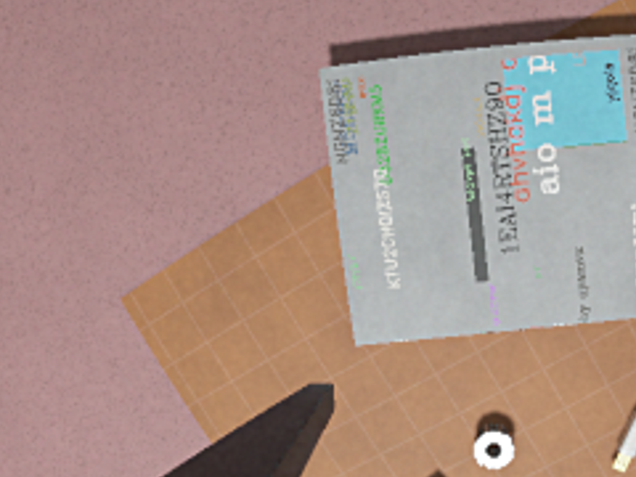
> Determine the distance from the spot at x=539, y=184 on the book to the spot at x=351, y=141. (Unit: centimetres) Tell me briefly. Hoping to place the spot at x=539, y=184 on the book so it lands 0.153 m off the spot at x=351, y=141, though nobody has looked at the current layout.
Around 11 cm, point to point.
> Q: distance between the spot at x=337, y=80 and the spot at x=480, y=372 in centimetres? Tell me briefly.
Somewhere around 19.9 cm.
